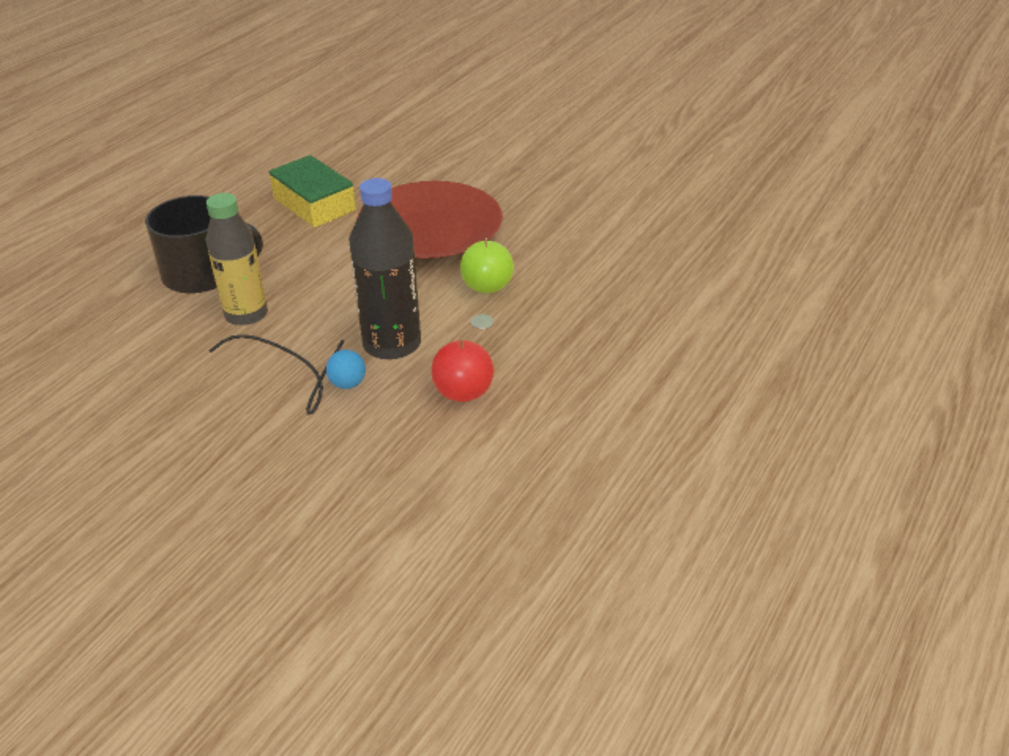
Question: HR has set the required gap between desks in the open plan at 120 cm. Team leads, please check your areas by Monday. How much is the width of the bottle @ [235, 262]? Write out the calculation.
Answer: Distance from the camera ≈ 107.4 cm
Edges: (211, 264), (256, 254)
Span in pixels = sqrt((256 - 211)^2 + (264 - 254)^2) = 46 px
Focal length ≈ 1020 px
Actual span = distance from the camera * span in pixels / focal length = 107.4 * 46 / 1020 = 4.8 cm
